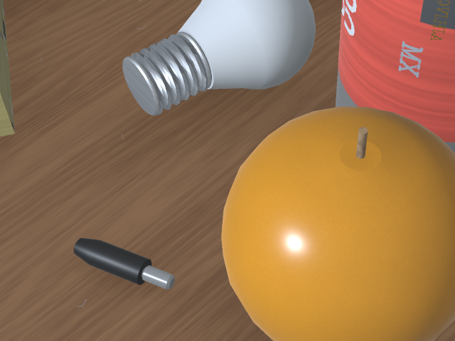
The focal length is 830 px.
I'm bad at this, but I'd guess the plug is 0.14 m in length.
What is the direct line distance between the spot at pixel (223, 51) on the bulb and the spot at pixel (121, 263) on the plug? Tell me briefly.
Close to 0.091 m.
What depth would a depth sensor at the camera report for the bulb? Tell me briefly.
Roughly 0.32 m.
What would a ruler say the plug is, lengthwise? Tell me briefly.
Around 0.039 m long.
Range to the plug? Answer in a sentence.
I'd say 0.287 m.
